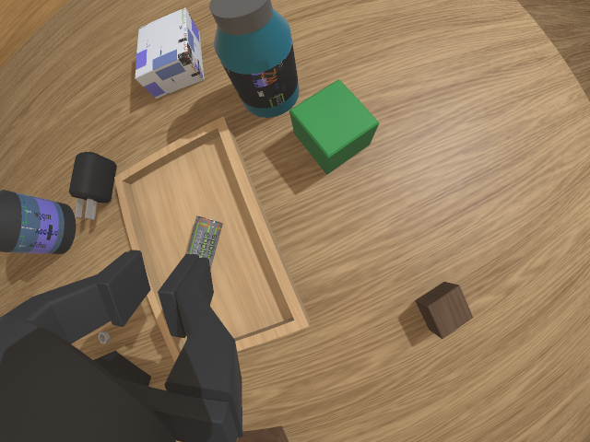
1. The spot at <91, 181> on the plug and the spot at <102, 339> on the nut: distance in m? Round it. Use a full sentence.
The Euclidean distance from the spot at <91, 181> on the plug to the spot at <102, 339> on the nut measures 0.13 m.
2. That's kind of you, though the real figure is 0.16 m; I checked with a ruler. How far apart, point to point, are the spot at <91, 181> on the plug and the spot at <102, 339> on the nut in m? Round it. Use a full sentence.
Taking depth into account, the spot at <91, 181> on the plug and the spot at <102, 339> on the nut are 0.16 m apart.
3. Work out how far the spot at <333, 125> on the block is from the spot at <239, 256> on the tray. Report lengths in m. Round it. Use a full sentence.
The direct distance between the spot at <333, 125> on the block and the spot at <239, 256> on the tray works out to 0.12 m.
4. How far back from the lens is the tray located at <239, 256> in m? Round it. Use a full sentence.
The camera is separated from the tray located at <239, 256> by 0.23 m.
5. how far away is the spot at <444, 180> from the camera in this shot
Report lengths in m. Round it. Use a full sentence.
Seen from the camera, the spot at <444, 180> lies at a depth of 0.22 m.
